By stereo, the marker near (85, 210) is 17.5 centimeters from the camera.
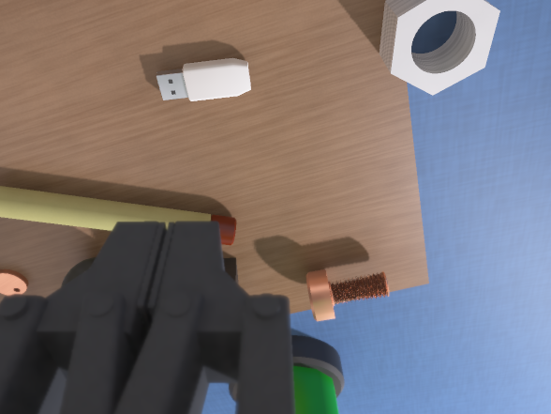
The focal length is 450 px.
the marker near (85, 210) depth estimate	17.5 centimeters.
